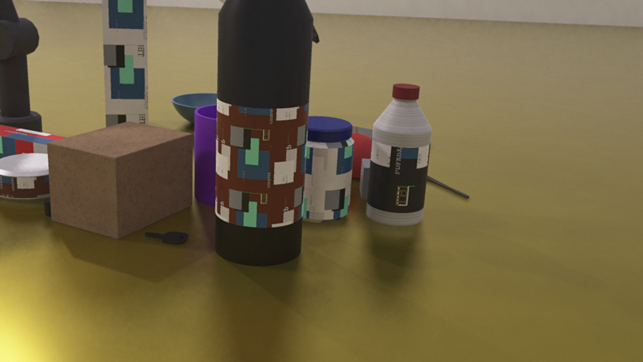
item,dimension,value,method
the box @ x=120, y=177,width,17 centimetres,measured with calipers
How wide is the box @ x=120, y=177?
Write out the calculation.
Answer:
Actual size = 17.0 cm (given)
There's nothing to calculate: the width is 17.0 cm.
